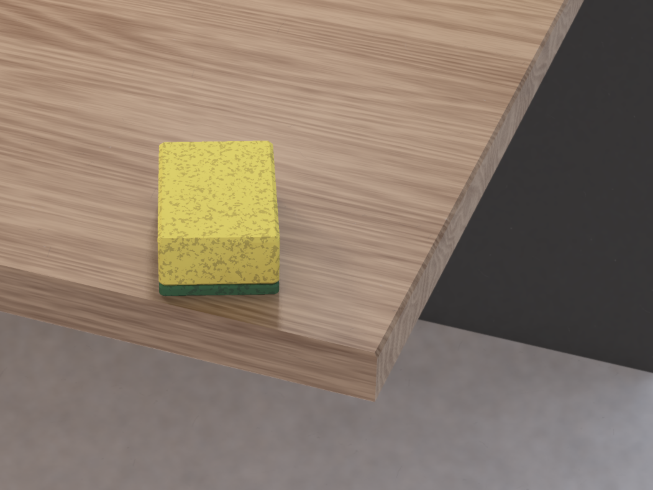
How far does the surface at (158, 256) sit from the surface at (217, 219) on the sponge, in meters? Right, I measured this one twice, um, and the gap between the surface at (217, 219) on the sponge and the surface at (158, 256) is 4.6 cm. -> I get 0.046 meters.
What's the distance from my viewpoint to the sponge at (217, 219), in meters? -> Depth: 1.295 meters.
